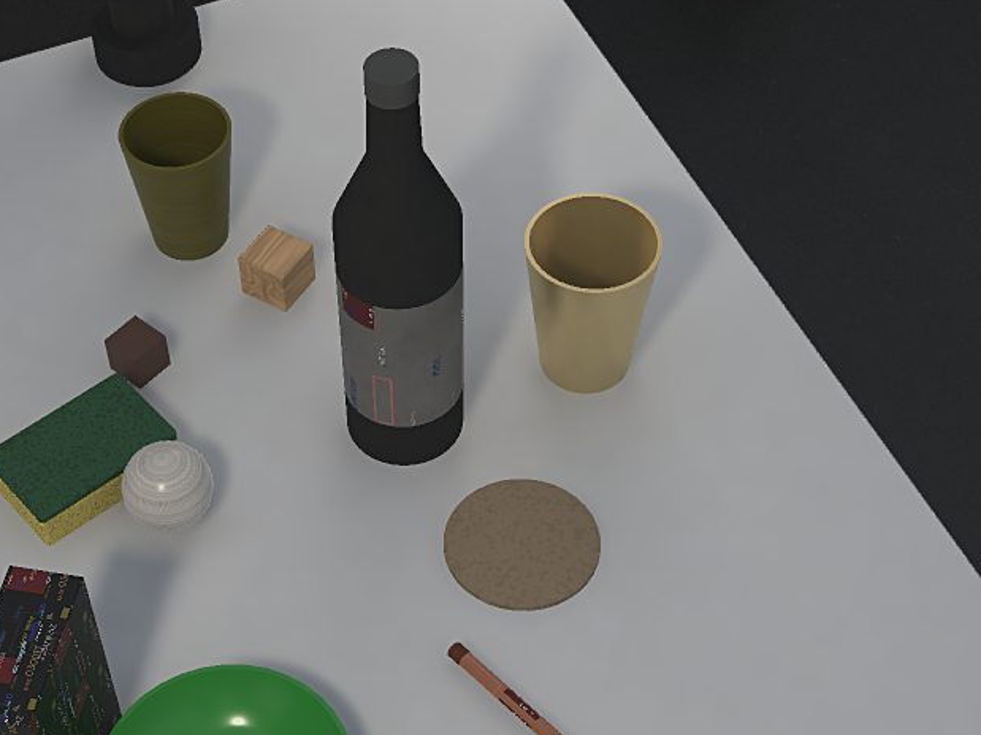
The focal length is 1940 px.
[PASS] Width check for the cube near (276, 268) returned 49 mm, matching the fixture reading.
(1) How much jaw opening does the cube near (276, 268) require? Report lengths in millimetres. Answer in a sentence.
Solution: Edge to edge, the cube near (276, 268) spans 49 mm.
